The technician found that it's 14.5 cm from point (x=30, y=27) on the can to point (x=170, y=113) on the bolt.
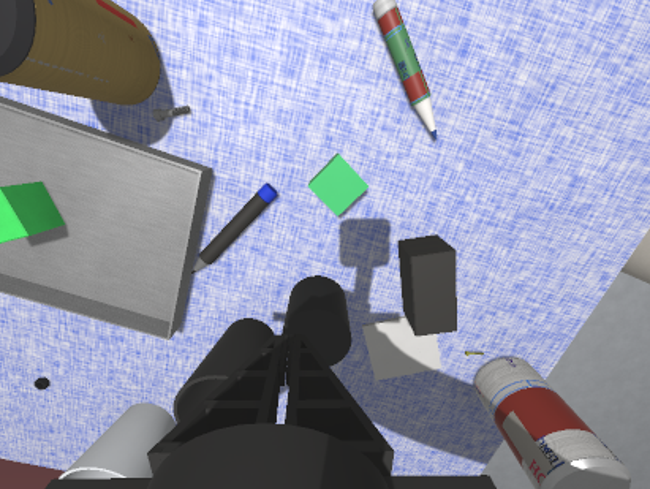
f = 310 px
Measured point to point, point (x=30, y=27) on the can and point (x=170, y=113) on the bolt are 14.5 cm apart.
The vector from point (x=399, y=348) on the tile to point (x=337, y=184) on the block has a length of 24.8 cm.
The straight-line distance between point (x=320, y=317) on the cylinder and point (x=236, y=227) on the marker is 14.1 cm.
